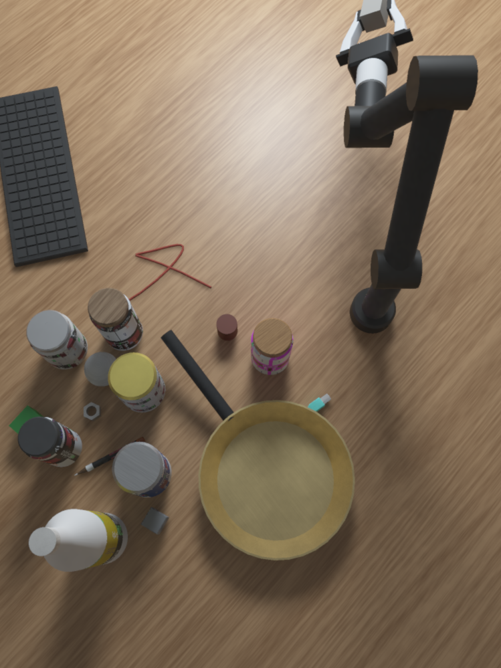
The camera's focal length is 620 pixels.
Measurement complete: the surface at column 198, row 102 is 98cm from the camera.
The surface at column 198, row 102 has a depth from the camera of 98cm.
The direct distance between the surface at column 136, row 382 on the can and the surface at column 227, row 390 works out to 14cm.
